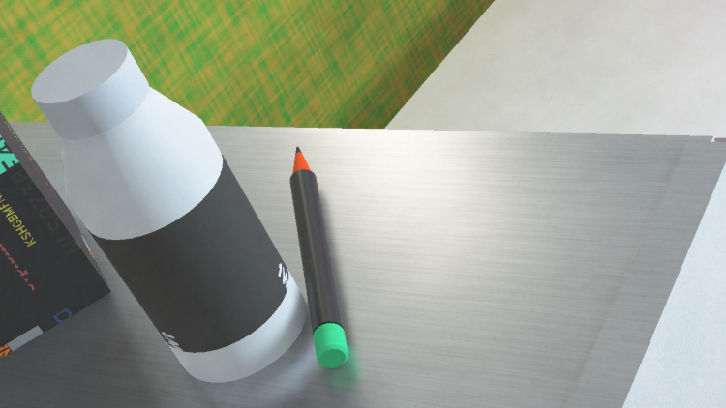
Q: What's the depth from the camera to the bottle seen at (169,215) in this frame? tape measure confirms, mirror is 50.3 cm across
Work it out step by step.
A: Real size ≈ 11.6 cm
Edge pixels: (63, 54), (270, 363)
Size in the image = √((270 - 63)² + (363 - 54)²) = 372 px
Focal length ≈ 1270 px
Distance = focal length × real size / size in the image = 1270 × 11.6 / 372 = 39.6 cm
